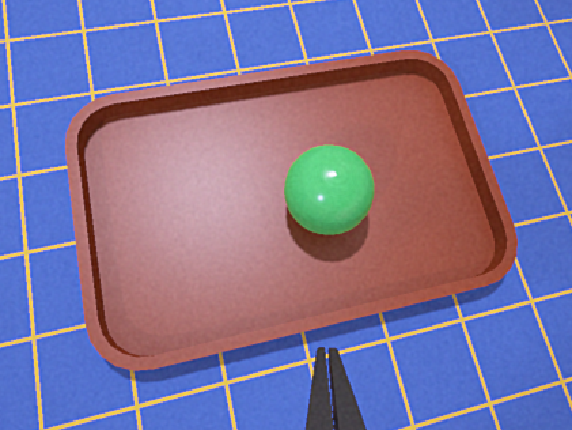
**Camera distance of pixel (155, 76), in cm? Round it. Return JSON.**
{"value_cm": 24}

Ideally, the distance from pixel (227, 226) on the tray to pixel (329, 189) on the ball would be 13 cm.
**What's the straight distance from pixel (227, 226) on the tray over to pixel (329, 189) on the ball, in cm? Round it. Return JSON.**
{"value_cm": 6}

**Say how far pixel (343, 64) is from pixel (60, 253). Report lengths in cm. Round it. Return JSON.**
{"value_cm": 18}

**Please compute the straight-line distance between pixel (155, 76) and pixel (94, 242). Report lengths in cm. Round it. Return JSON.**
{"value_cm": 10}

